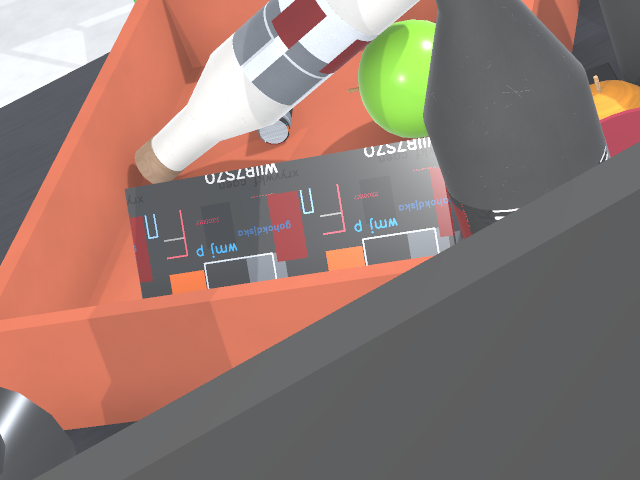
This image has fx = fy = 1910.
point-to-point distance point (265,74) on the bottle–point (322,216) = 7 inches
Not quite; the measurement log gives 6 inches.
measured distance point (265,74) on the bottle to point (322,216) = 6 inches
